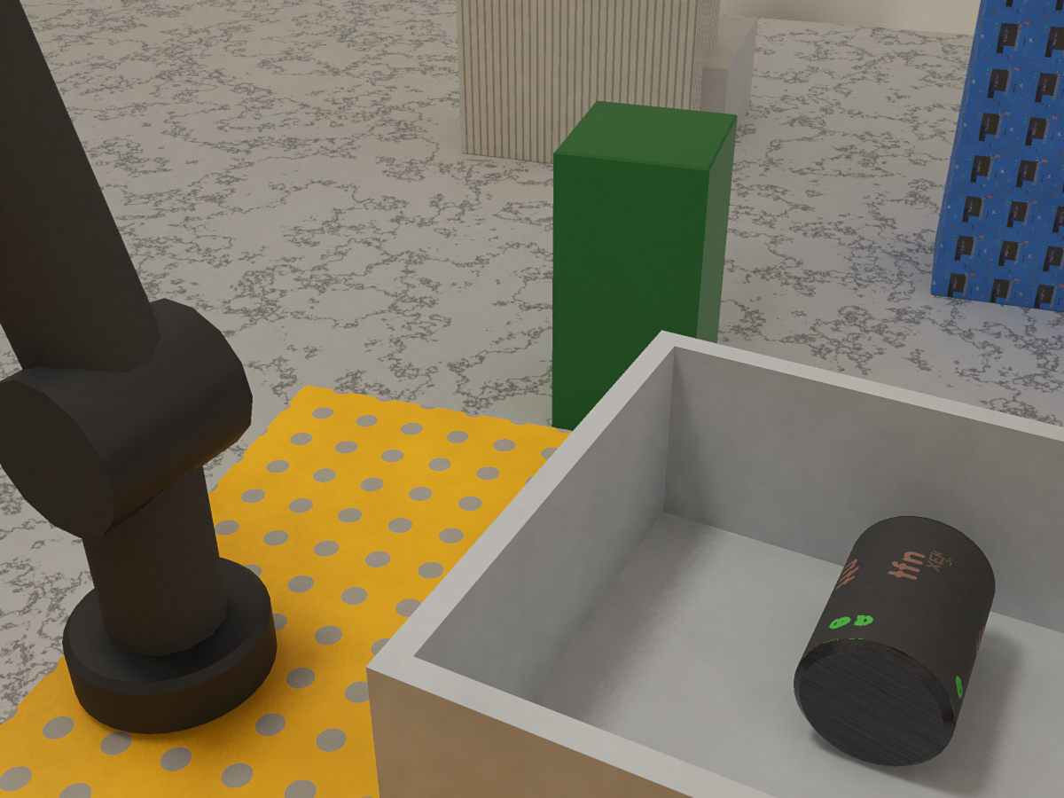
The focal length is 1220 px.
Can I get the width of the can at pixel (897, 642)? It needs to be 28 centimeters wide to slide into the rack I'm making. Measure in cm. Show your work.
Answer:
Distance ~ 57.3 cm
Edges: (820, 616), (973, 662)
Size in pixels = sqrt((973 - 820)**2 + (662 - 616)**2) = 160 px
True size = distance * size in pixels / focal length = 57.3 * 160 / 1220 = 7.5 cm
